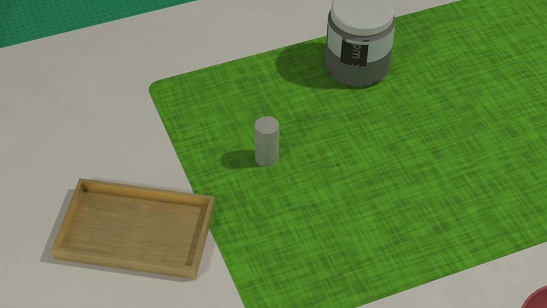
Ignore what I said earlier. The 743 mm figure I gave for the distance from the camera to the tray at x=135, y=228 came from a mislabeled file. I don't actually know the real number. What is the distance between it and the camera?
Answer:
1113 mm
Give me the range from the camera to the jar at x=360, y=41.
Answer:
1210 mm
